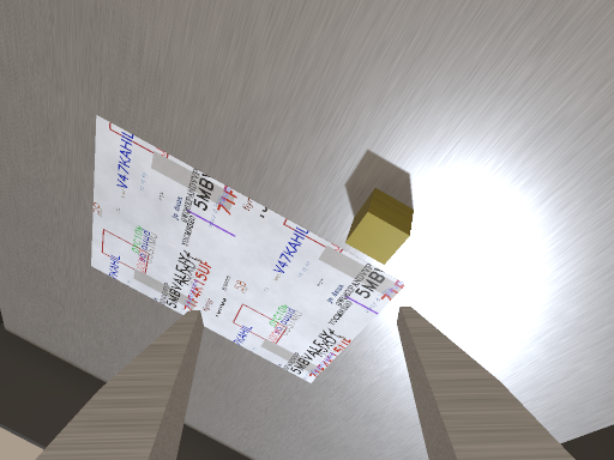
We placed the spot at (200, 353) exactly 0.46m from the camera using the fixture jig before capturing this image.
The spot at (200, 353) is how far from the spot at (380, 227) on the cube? 0.318m
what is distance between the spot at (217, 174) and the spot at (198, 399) 0.38m
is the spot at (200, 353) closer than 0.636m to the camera yes
